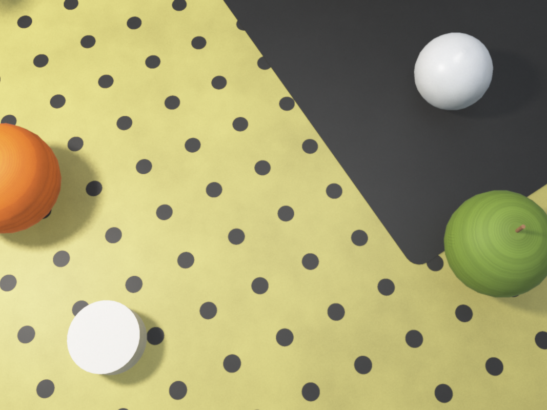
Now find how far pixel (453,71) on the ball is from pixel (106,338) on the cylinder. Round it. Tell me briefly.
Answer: That's roughly 30 cm.
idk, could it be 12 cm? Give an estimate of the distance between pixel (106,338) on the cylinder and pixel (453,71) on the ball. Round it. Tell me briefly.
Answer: It comes to 30 cm.
